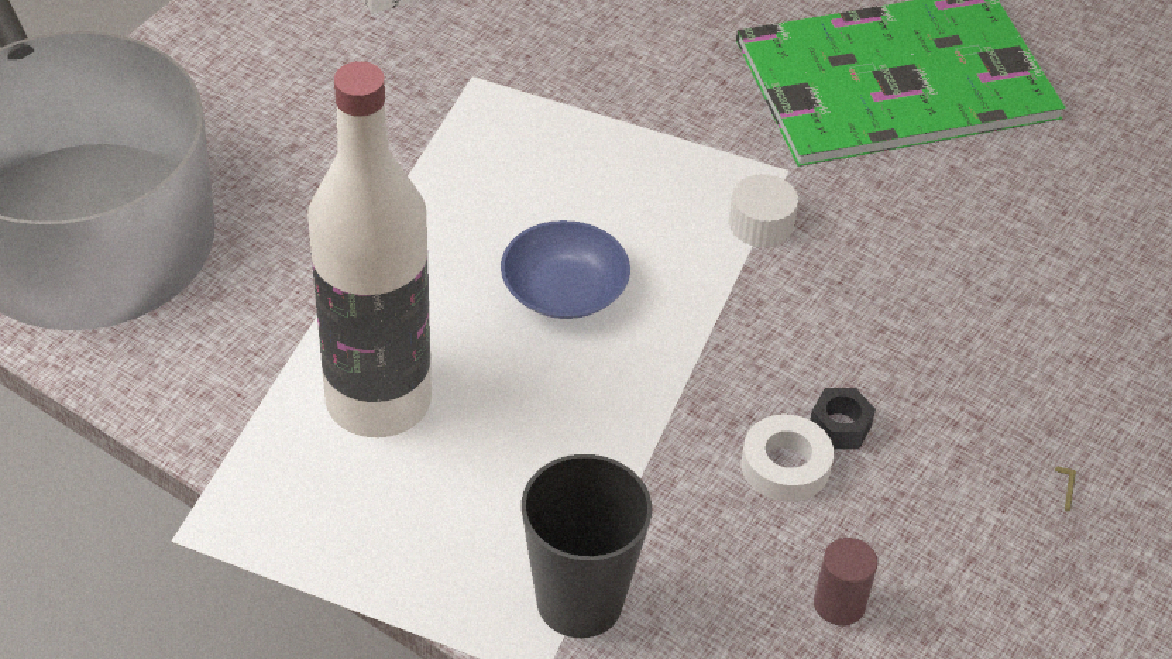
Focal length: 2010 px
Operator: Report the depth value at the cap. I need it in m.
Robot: 1.5
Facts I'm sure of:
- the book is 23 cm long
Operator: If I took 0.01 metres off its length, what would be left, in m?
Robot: 0.22
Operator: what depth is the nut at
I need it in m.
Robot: 1.43
